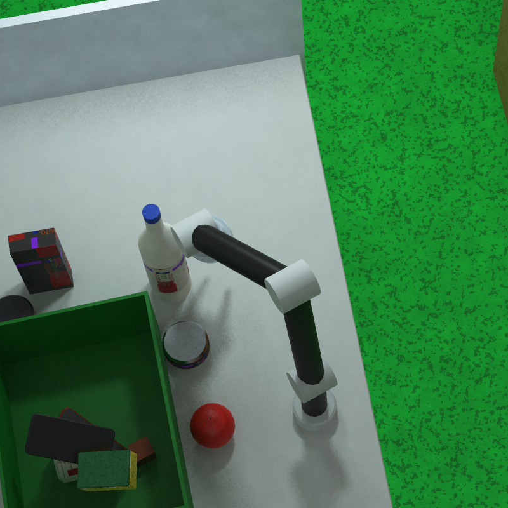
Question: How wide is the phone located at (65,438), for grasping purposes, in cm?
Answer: Just about 7 cm.

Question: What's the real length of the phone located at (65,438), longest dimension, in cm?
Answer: Estimated 14 cm.

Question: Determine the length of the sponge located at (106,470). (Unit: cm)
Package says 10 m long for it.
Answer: That 10 m doesn't fit this picture. I'd estimate 10 cm.

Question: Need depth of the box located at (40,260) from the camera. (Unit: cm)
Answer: I'd say 270 cm.

